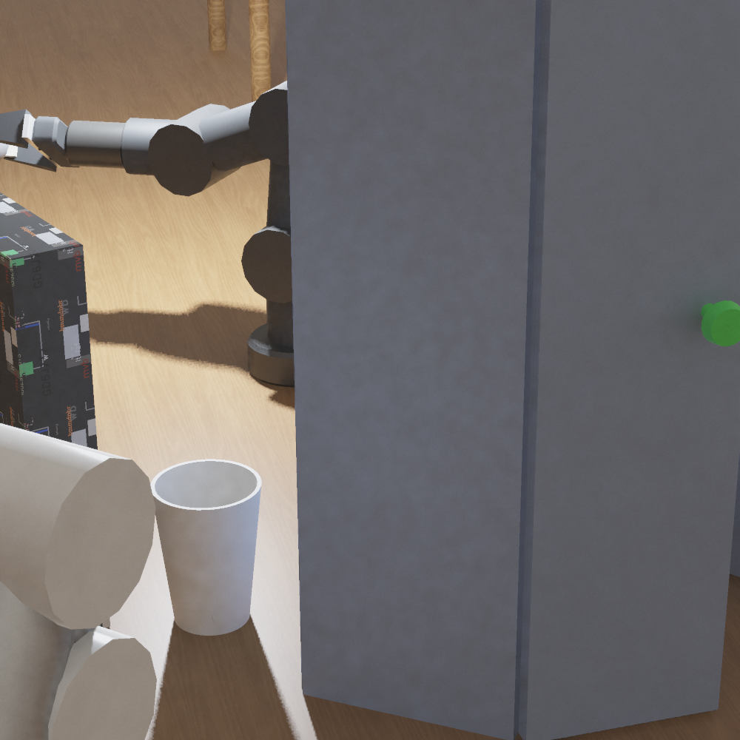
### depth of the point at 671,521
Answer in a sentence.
It's about 117.3 centimetres away.

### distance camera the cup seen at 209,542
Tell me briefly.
129.9 centimetres or so.

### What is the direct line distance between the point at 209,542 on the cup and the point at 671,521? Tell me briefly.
Looks like 33 centimetres.

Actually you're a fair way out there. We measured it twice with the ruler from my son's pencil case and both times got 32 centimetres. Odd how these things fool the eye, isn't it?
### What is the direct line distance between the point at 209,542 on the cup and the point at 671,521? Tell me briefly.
32 centimetres, going by the figure you gave.

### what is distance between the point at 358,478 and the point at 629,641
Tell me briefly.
Straight line: 20 centimetres.

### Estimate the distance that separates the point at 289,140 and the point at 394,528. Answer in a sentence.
I get 25.3 centimetres.

